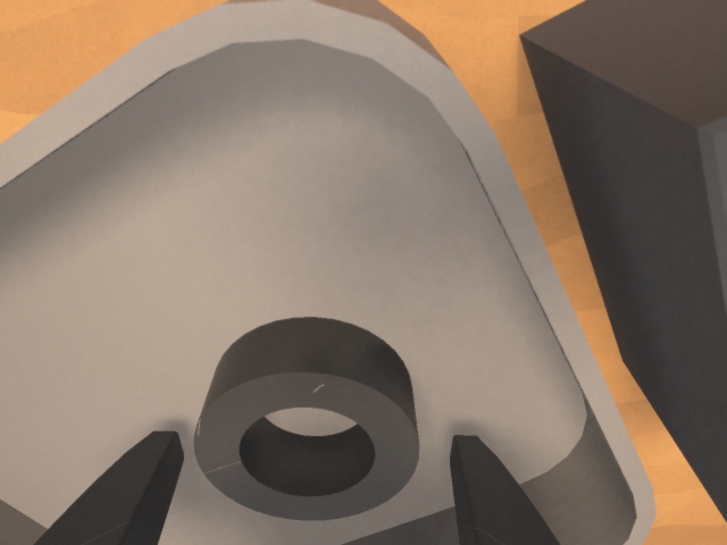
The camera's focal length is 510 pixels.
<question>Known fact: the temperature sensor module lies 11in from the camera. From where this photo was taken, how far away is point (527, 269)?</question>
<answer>around 3.2in</answer>
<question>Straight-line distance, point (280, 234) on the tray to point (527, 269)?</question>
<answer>around 2.1in</answer>
